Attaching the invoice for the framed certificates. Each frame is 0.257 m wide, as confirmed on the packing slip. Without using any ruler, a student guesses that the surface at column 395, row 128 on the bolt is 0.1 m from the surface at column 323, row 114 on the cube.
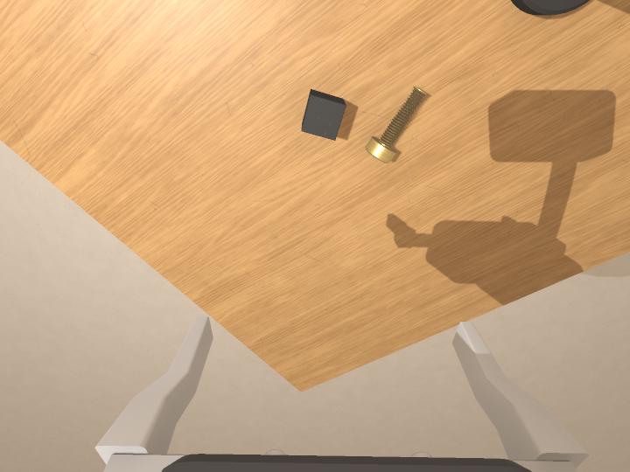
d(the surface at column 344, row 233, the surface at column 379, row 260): 0.064 m
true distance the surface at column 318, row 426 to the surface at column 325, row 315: 1.648 m
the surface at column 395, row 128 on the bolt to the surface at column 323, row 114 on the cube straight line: 0.074 m
